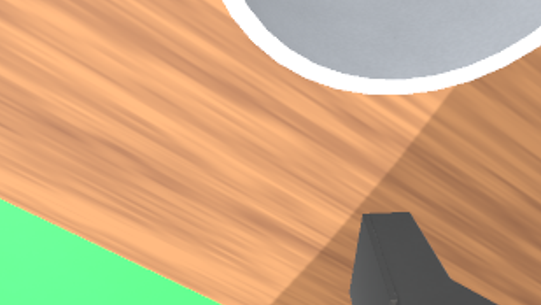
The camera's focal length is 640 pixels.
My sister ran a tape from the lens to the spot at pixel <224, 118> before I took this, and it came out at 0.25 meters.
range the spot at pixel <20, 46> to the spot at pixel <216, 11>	0.07 meters
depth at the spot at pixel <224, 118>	0.25 meters
